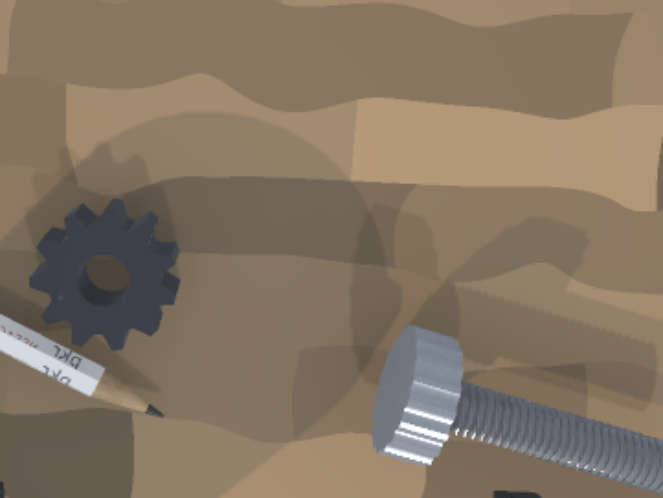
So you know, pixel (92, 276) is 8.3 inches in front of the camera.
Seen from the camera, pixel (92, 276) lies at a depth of 8.3 inches.
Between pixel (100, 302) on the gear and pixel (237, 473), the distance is 2.2 inches.
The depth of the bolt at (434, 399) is 7.7 inches.
